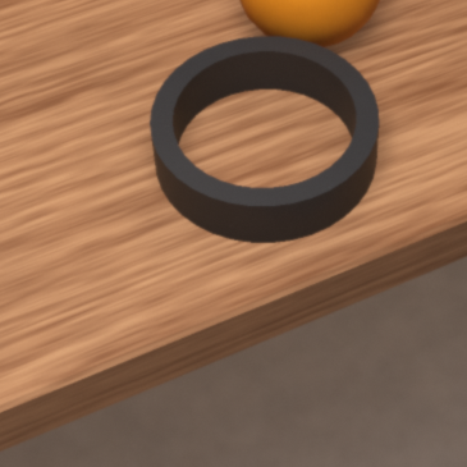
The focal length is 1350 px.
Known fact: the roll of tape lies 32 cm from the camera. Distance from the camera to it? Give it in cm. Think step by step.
Distance from the camera = 32.0 cm (your figure)
So the depth is 32.0 cm.
